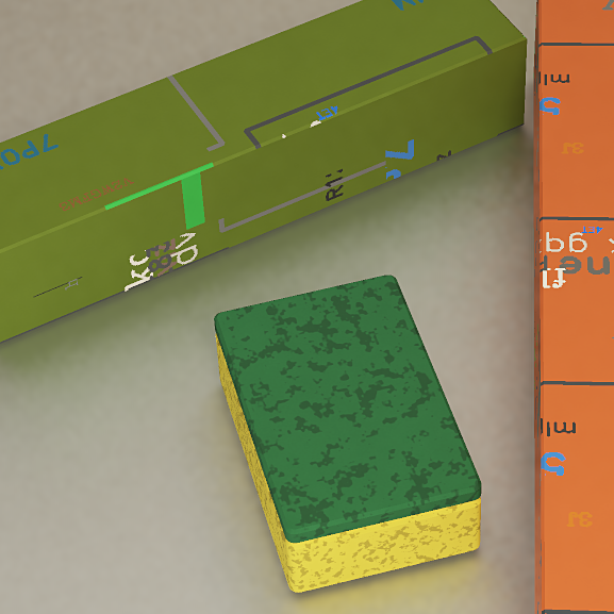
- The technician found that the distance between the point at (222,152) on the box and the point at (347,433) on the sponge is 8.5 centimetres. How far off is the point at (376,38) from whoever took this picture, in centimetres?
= 58.4
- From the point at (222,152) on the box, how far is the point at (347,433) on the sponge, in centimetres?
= 8.5
